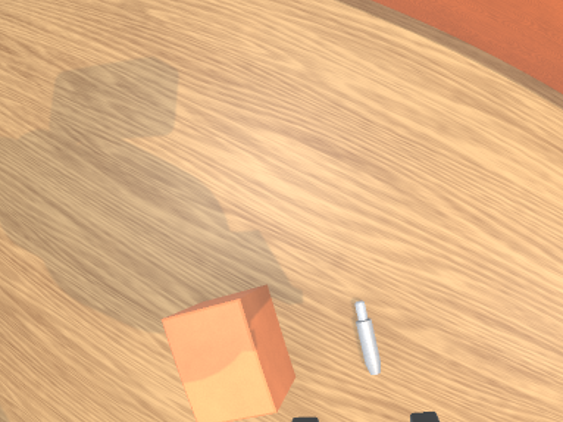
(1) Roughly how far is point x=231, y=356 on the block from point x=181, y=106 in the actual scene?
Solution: Approximately 15.6 cm
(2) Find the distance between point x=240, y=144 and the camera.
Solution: Approximately 26.2 cm
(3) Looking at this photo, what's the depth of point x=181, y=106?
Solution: Approximately 27.2 cm
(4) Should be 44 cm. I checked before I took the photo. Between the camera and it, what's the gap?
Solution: 44 cm
